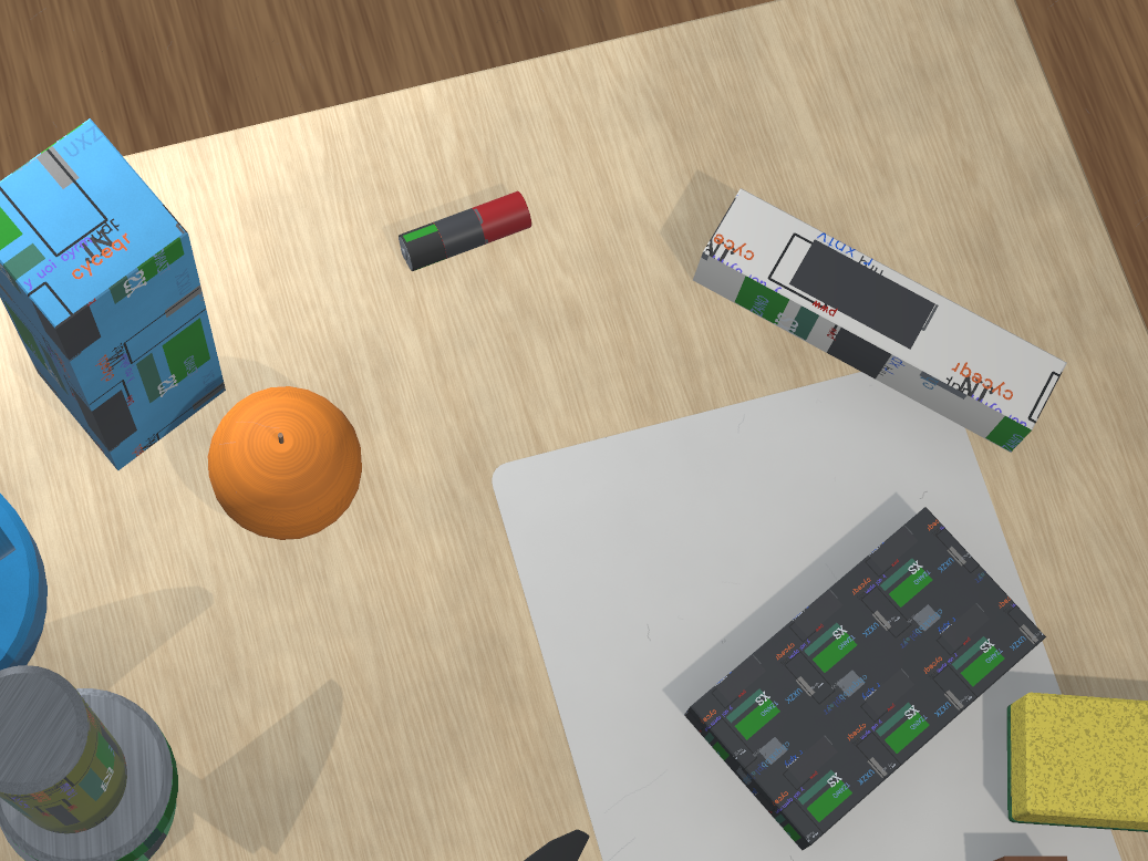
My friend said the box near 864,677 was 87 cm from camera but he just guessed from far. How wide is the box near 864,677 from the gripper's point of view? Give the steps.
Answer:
Distance from the camera ≈ 102.7 cm
Endpoints: (806, 608), (924, 744)
Apparent span = sqrt((924 - 806)^2 + (744 - 608)^2) = 180 px
Focal length ≈ 2040 px
Physical span = distance from the camera * apparent span / focal length = 102.7 * 180 / 2040 = 9.1 cm
